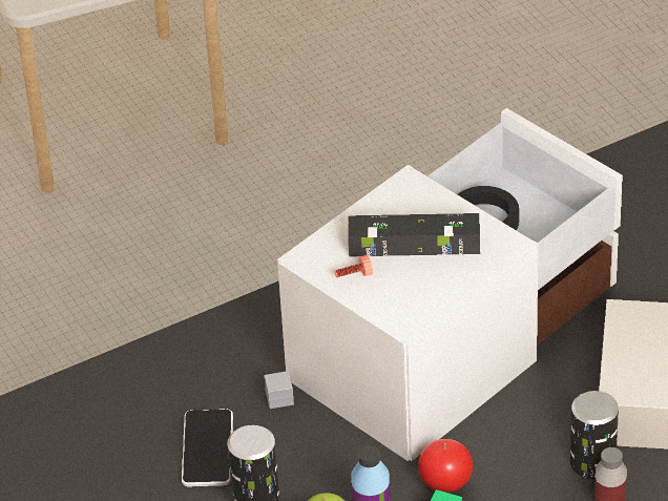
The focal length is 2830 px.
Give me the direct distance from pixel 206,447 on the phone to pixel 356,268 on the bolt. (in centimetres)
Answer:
~35 centimeters.
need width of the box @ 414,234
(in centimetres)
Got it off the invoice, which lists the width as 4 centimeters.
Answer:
4 centimeters.
